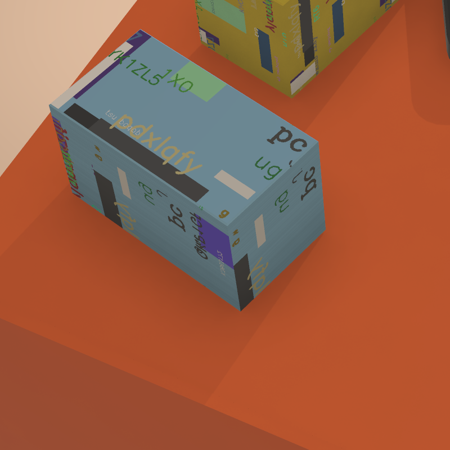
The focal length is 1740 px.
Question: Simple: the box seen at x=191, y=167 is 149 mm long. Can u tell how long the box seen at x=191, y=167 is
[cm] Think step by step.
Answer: Physical size = 14.9 cm (as stated)
Answer: 14.9 cm
